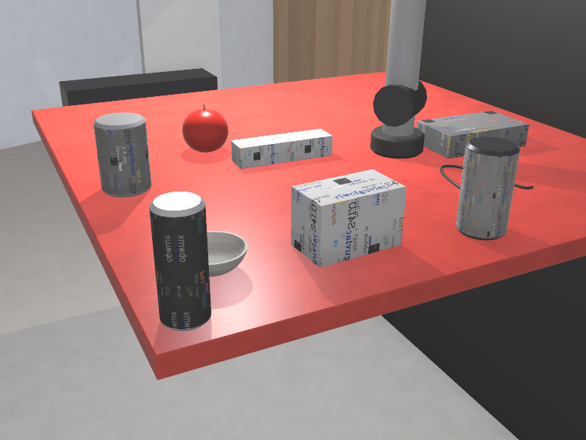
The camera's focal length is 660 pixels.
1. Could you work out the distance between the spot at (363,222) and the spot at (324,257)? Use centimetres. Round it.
6 centimeters
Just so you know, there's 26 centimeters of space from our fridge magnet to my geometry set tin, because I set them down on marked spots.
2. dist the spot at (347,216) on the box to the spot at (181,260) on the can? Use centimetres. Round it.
23 centimeters
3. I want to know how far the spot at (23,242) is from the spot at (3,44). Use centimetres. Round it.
133 centimeters
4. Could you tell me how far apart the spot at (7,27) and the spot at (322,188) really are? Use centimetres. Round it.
303 centimeters
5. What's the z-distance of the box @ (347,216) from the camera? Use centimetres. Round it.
77 centimeters
